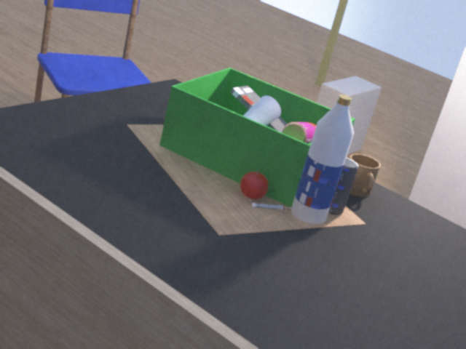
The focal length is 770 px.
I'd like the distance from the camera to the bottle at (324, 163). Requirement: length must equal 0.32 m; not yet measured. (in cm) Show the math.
Real size ≈ 31.7 cm
Endpoints: (305, 221), (346, 95)
Size in pixels = √((346 − 305)² + (221 − 95)²) = 133 px
Distance from the camera = focal length × real size ÷ size in pixels = 770 × 31.7 ÷ 133 = 183.5 cm
